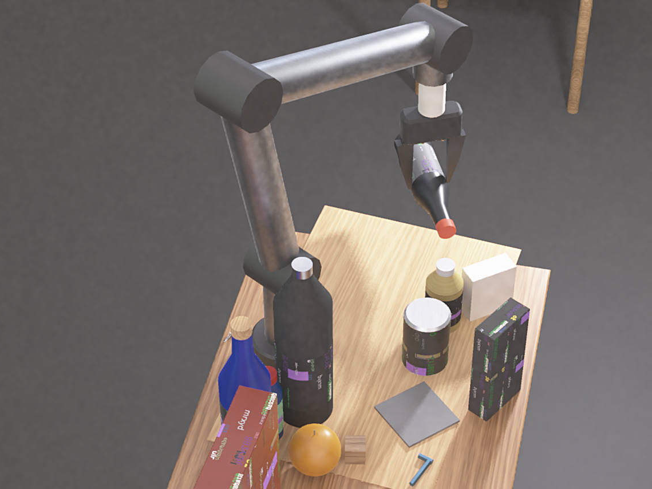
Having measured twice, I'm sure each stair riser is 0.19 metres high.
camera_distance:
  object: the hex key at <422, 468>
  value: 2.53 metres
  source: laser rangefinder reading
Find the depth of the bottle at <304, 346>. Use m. approximately 2.47 metres
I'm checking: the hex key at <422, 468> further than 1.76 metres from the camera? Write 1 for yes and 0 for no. 1
